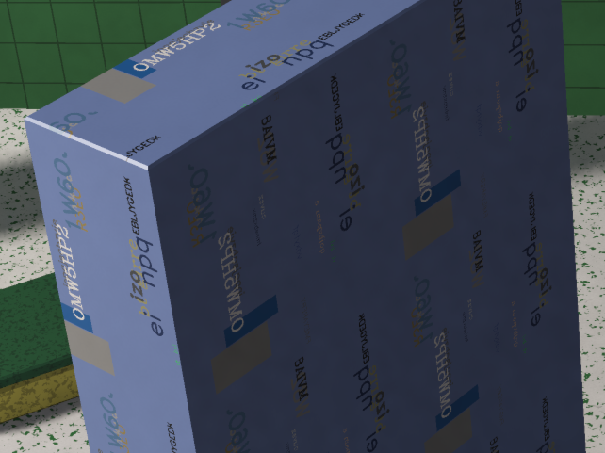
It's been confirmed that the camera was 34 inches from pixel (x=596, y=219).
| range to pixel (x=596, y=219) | 34 inches. |
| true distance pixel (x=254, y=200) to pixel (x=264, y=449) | 2.7 inches. |
